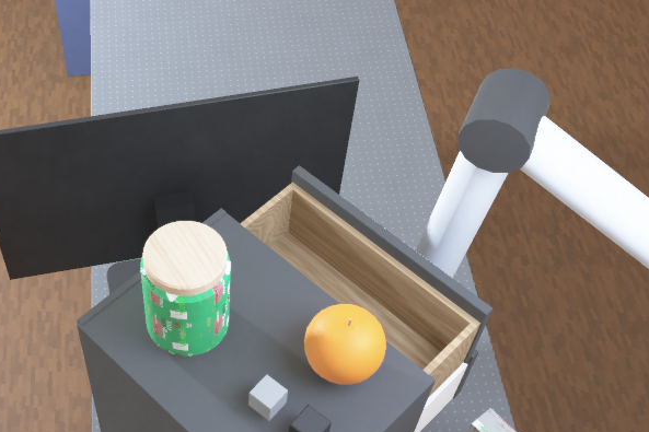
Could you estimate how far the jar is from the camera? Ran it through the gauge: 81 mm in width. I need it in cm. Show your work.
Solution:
True size = 8.1 cm, as given
Opposite edges: (142, 288), (229, 288)
Apparent size = 229 - 142 = 87 px
Focal length ≈ 940 px
Distance = focal length · true size / apparent size = 940 · 8.1 / 87 = 87.5 cm
